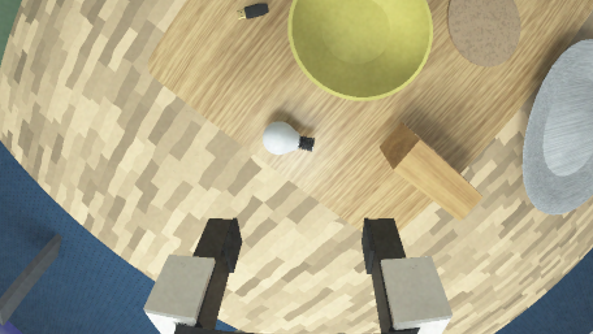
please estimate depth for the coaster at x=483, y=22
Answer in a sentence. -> The camera is 22 centimeters from the coaster at x=483, y=22.
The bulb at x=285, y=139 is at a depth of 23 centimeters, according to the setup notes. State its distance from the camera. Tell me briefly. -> 23 centimeters, going by the figure you gave.
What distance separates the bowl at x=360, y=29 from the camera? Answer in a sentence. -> That's 21 centimeters.
